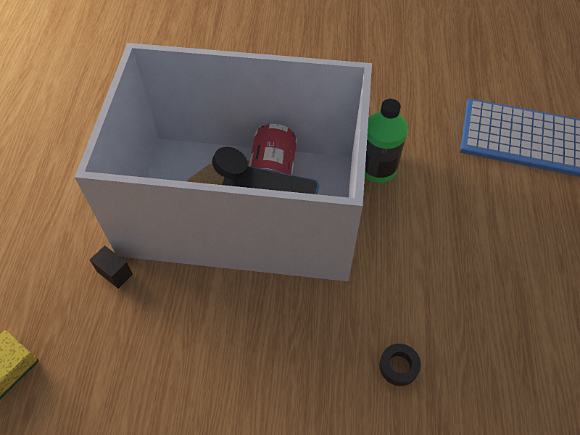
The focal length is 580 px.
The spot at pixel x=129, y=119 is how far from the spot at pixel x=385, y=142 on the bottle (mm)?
~409mm.
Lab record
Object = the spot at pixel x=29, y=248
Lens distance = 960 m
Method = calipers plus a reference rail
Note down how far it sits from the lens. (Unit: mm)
About 959mm, going by the photo. Is 960 m a typo?
